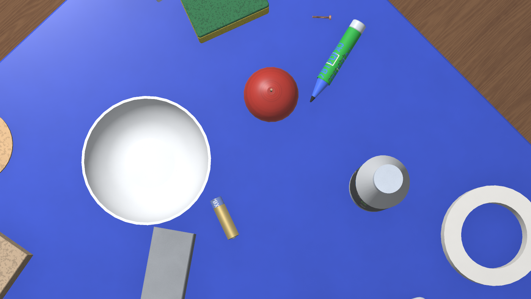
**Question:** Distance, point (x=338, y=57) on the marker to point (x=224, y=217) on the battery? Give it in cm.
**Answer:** 23 centimeters.

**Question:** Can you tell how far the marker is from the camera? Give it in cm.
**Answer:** 128.9 centimeters.

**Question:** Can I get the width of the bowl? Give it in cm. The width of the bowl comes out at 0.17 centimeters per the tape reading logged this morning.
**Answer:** About 14.7 centimeters, going by the photo. Is 0.17 centimeters a typo?

